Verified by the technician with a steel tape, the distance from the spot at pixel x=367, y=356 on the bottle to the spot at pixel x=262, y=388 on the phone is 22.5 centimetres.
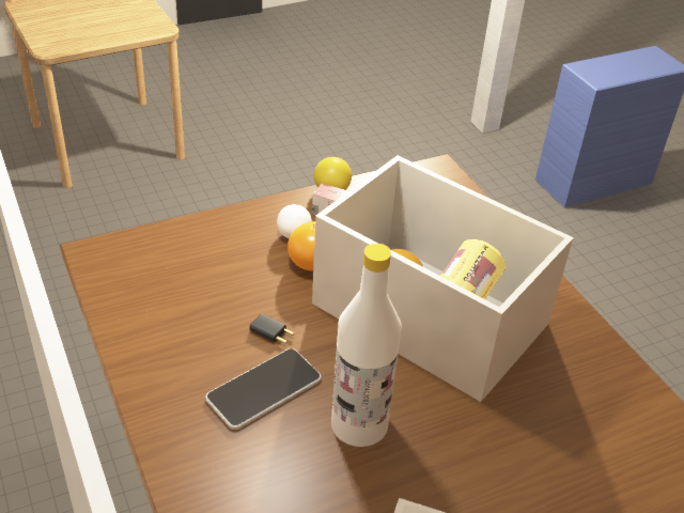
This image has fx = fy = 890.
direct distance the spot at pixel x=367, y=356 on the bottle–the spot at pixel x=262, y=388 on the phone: 22.5 centimetres.
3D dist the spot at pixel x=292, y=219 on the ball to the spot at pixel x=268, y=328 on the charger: 21.6 centimetres.
